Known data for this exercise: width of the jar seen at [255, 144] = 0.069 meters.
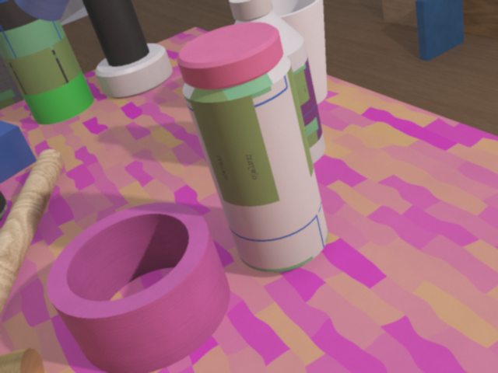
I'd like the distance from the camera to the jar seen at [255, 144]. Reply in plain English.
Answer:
The jar seen at [255, 144] has a depth from the camera of 0.348 meters.
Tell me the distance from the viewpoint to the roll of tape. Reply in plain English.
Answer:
Along the camera's viewing axis, the roll of tape is 0.345 meters out.
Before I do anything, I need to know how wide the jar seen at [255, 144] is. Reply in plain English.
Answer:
For the jar seen at [255, 144], the width is 0.069 meters.
